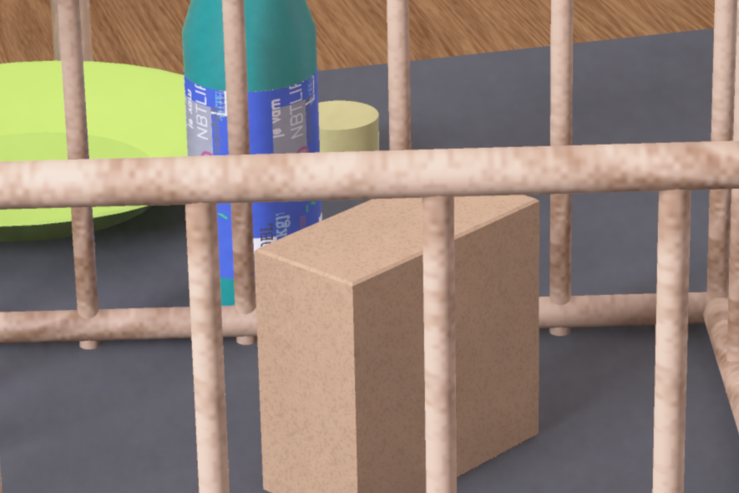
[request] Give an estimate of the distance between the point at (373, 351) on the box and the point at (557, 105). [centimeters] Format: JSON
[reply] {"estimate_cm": 14.1}
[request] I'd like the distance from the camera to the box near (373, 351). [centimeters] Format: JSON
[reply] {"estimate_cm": 84}
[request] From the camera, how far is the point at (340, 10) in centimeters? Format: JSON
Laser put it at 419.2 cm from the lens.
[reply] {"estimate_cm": 419.2}
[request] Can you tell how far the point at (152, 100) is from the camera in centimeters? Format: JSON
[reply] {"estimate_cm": 114.7}
